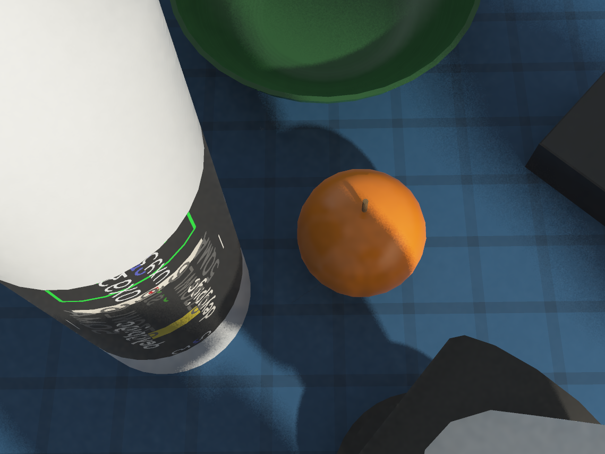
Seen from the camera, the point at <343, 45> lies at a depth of 42 cm.
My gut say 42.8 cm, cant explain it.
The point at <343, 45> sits 42 cm from the camera.
